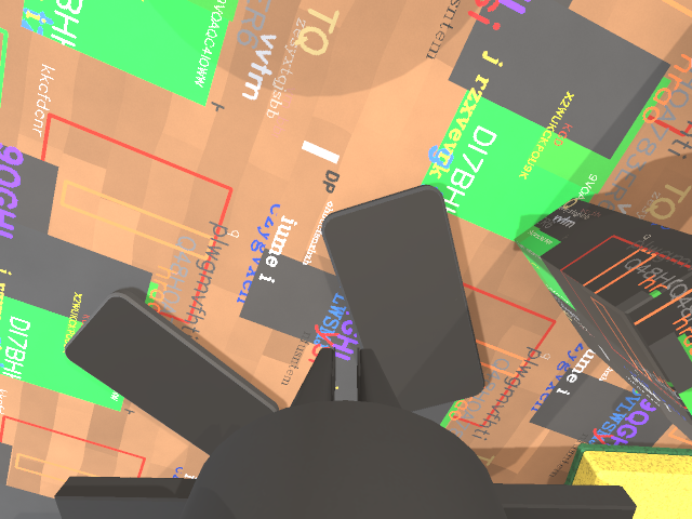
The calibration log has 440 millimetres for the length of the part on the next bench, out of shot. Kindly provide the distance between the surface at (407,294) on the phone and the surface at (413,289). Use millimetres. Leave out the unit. 5
